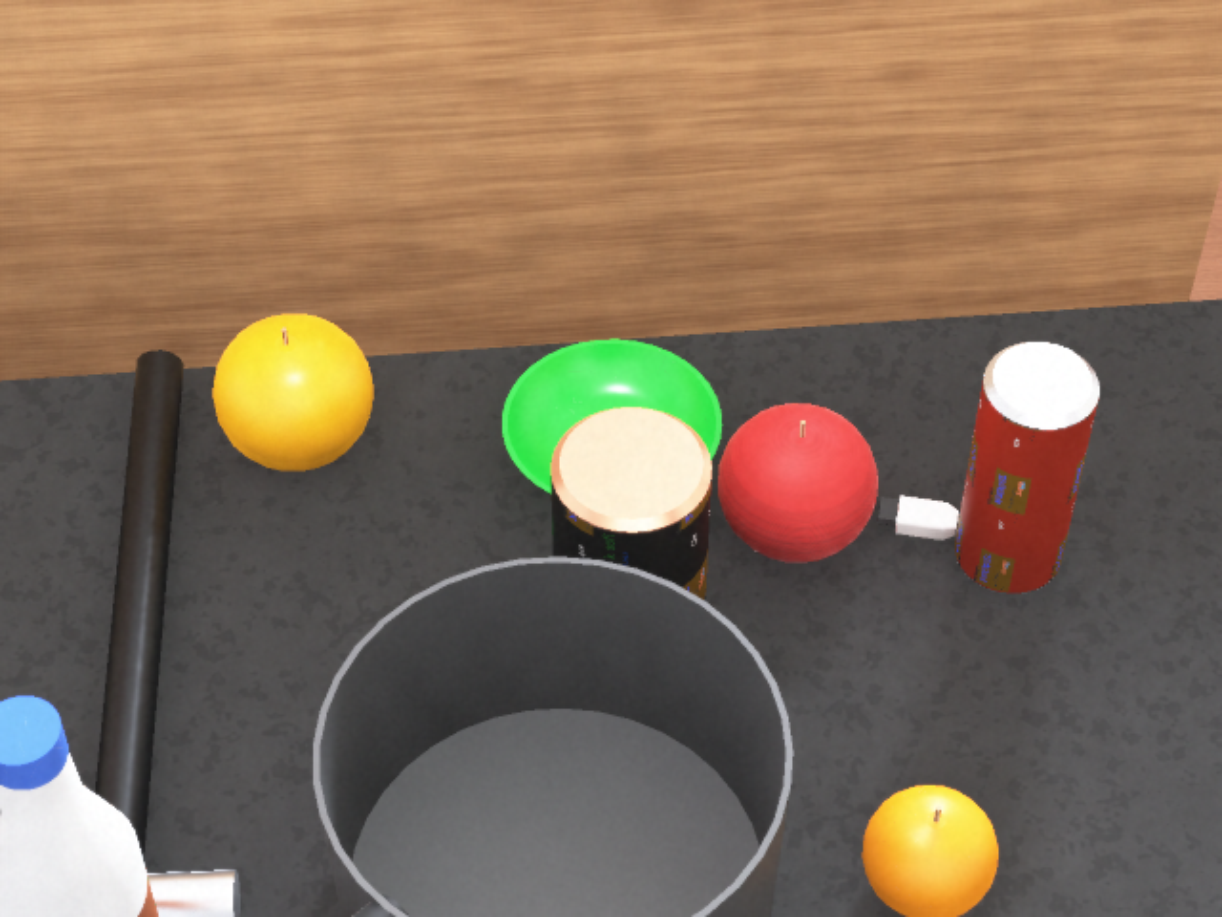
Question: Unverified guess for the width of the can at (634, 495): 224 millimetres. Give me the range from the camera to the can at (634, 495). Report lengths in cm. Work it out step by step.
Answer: True span ≈ 7.1 cm
Edges: (553, 498), (709, 506)
Span in pixels = sqrt((709 - 553)^2 + (506 - 498)^2) = 156 px
Focal length ≈ 2530 px
Distance = focal length * true span / span in pixels = 2530 * 7.1 / 156 = 115.1 cm
